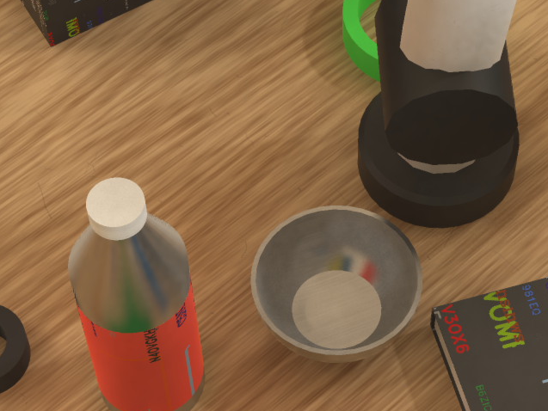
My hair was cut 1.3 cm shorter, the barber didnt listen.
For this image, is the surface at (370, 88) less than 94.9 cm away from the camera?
Nope
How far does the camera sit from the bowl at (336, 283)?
107.3 cm
